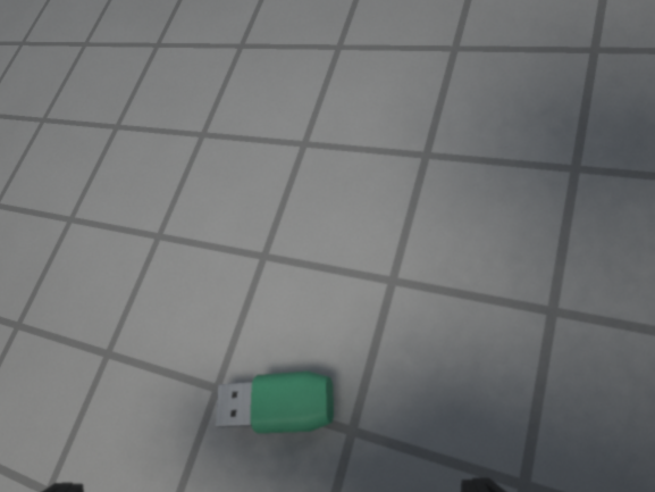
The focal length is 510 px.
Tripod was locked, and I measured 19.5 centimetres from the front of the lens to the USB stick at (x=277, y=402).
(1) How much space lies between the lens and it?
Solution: 19.5 centimetres
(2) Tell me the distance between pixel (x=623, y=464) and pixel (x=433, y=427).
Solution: 6.2 centimetres
